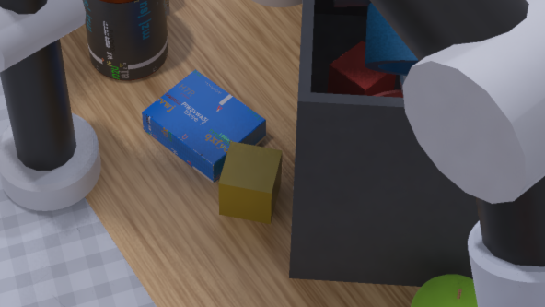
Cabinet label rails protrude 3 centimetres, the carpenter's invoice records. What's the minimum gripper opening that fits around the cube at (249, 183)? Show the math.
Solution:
Depth ≈ 98.1 cm
Opposite edges: (220, 176), (279, 188)
Span in pixels = √((279 − 220)² + (188 − 176)²) = 60 px
Focal length ≈ 1200 px
Actual span = depth × span in pixels ÷ focal length = 98.1 × 60 ÷ 1200 = 4.9 cm
